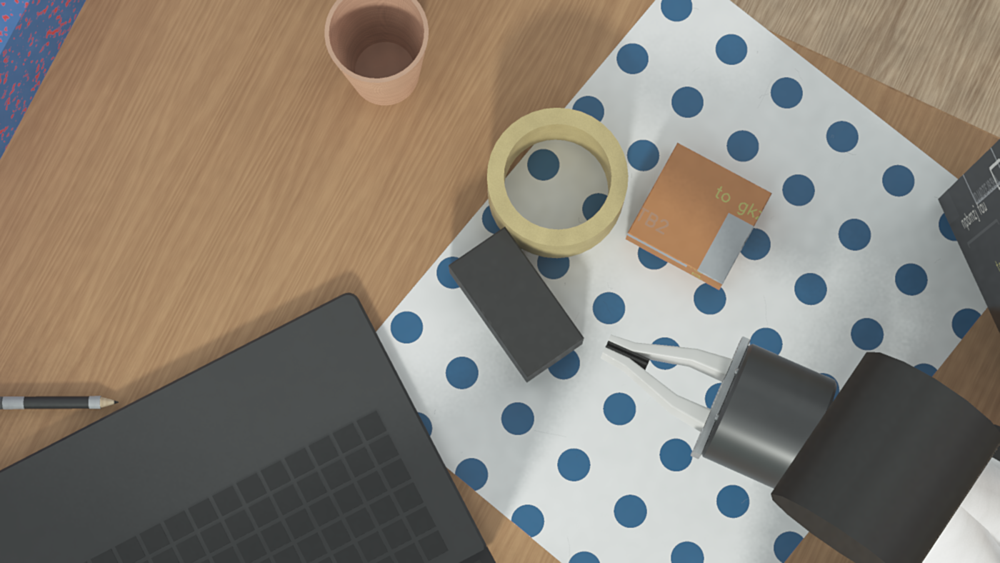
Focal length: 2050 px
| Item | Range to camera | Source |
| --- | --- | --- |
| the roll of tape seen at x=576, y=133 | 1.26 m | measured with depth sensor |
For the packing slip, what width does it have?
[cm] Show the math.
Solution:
Distance = 126.0 cm, as given
Opposite edges: (487, 182), (627, 182)
Span in the image = 627 - 487 = 140 px
Real span = distance * span in the image / focal length = 126.0 * 140 / 2050 = 8.6 cm
